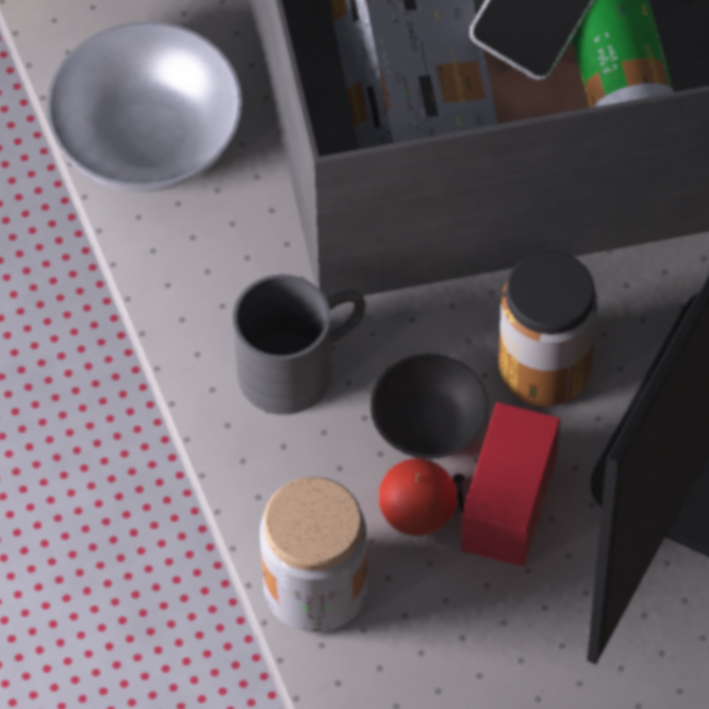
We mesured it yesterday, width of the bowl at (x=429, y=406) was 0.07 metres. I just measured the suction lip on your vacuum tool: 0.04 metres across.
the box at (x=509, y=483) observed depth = 2.28 metres
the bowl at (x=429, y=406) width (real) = 0.07 metres
